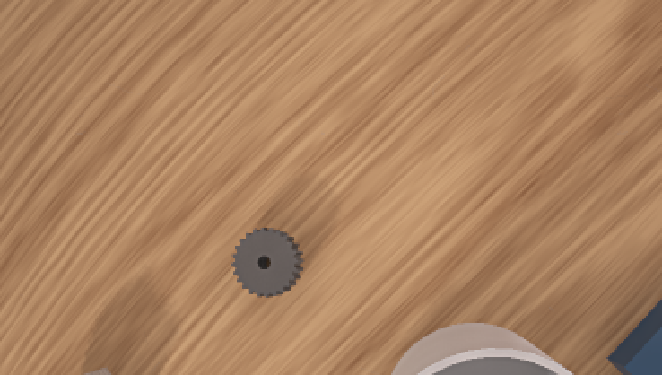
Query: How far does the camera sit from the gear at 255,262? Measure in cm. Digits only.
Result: 29.4
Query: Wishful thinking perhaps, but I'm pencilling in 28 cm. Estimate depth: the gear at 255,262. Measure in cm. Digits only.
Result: 29.4
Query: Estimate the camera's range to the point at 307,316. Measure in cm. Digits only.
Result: 30.3
